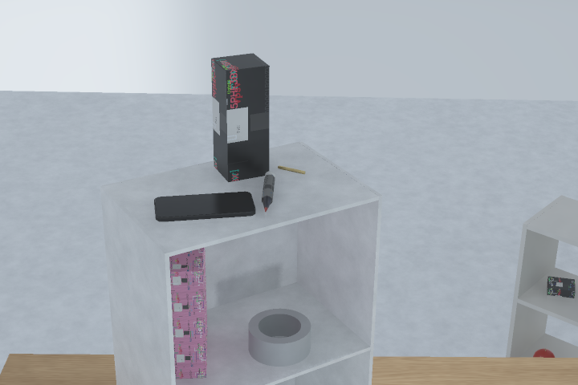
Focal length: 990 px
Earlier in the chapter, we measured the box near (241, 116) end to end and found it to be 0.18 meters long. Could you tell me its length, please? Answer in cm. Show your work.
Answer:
True size = 18.0 cm (your figure)
So the length is 18.0 cm.
